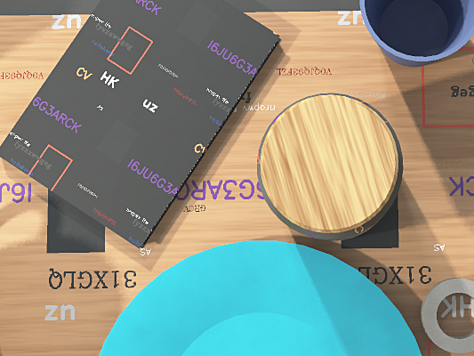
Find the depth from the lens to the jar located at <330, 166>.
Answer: Approximately 663 millimetres.
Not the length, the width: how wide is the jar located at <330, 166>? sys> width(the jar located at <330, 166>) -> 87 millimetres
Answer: Based on your figure, 87 millimetres.
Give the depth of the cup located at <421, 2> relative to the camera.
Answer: 837 millimetres from the camera.
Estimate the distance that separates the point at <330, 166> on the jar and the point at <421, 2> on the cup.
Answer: It comes to 212 millimetres.
